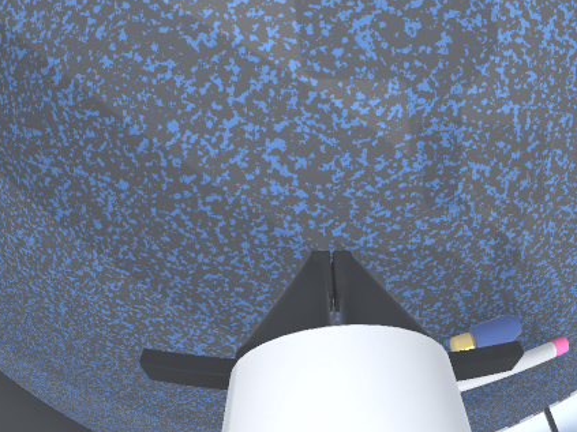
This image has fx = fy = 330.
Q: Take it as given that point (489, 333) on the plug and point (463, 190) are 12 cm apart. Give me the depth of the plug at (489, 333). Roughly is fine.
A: The camera is 20 cm from the plug at (489, 333).
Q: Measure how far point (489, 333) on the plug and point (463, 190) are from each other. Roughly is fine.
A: I get 12 cm.
